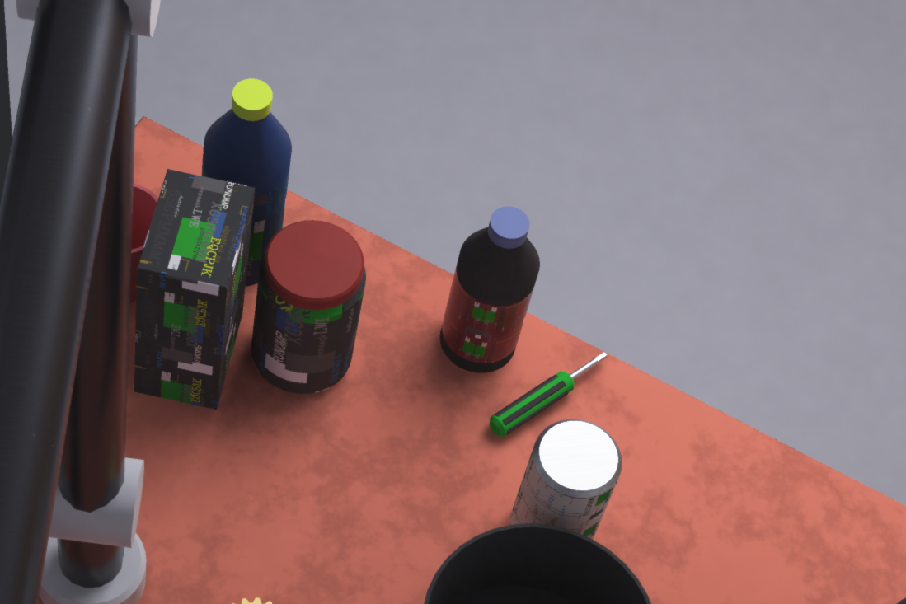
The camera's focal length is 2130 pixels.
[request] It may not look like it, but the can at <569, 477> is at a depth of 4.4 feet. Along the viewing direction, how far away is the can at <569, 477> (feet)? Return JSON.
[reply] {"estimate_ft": 4.4}
